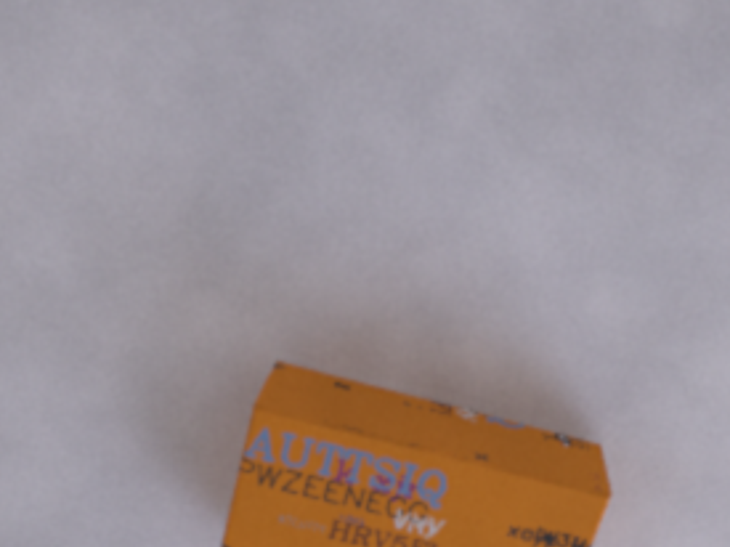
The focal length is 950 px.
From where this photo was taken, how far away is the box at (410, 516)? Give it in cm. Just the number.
18.8
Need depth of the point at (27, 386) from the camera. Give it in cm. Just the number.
21.3
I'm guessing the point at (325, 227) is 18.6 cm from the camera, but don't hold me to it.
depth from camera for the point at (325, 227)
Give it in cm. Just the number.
19.4
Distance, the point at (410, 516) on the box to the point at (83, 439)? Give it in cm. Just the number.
7.5
